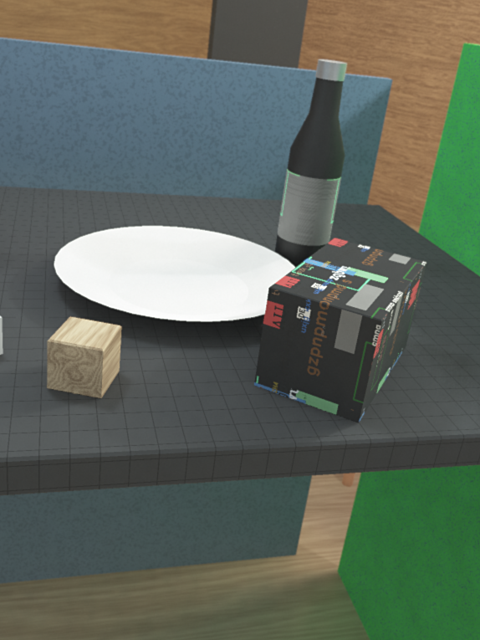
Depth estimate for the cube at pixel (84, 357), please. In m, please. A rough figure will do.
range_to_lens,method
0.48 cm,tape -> It looks closer to 0.48 m, so I'd double-check that 0.48 cm.
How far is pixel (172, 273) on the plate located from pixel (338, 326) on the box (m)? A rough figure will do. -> 0.28 m
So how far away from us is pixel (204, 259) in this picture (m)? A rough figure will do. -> 0.76 m
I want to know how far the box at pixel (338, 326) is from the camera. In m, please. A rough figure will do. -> 0.49 m
